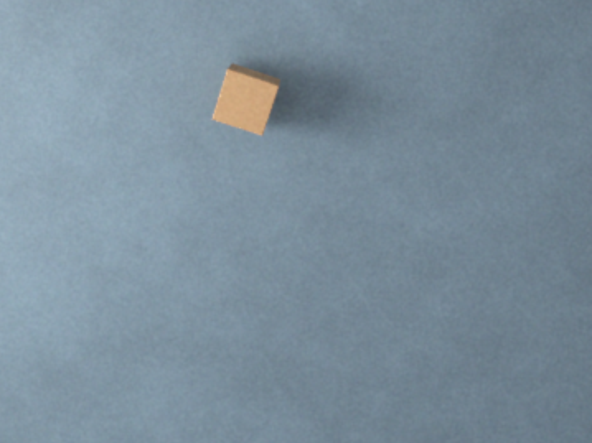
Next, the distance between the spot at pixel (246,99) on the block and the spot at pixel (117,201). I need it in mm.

106 mm

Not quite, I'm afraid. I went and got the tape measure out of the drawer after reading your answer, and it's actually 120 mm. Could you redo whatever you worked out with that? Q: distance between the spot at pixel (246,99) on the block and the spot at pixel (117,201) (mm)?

120 mm

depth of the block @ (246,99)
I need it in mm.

365 mm

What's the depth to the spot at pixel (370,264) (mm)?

435 mm

